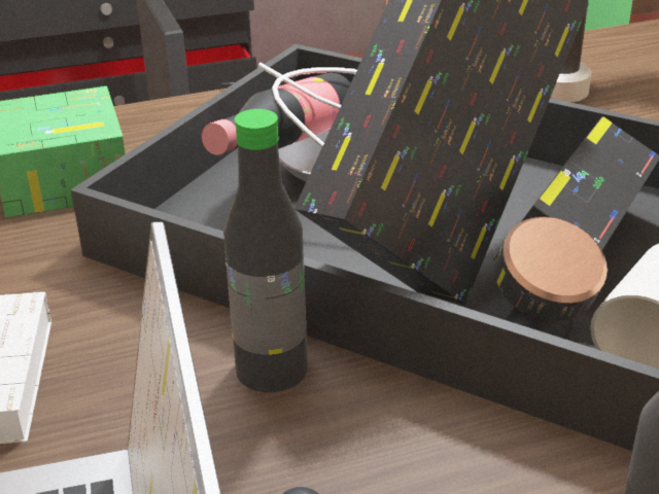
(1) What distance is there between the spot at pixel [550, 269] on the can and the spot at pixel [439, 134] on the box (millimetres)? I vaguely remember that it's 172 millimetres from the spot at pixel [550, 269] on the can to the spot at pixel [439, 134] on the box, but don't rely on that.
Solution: The Euclidean distance from the spot at pixel [550, 269] on the can to the spot at pixel [439, 134] on the box measures 141 millimetres.
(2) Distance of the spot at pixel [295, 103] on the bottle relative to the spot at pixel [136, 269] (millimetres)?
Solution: Taking depth into account, the spot at pixel [295, 103] on the bottle and the spot at pixel [136, 269] are 228 millimetres apart.
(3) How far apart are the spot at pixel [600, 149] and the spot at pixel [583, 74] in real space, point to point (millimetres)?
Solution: The segment joining the spot at pixel [600, 149] and the spot at pixel [583, 74] has a length of 310 millimetres.
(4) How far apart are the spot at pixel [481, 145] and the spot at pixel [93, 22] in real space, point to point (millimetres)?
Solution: Straight-line distance, the spot at pixel [481, 145] to the spot at pixel [93, 22]: 1773 millimetres.
